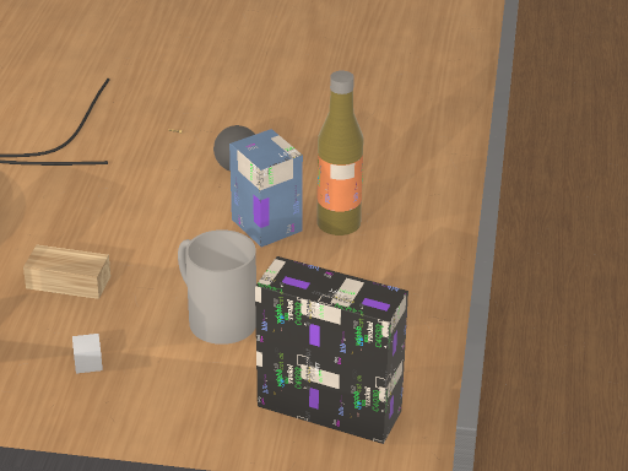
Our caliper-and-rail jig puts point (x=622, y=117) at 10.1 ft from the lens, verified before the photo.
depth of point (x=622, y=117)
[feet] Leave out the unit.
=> 10.1
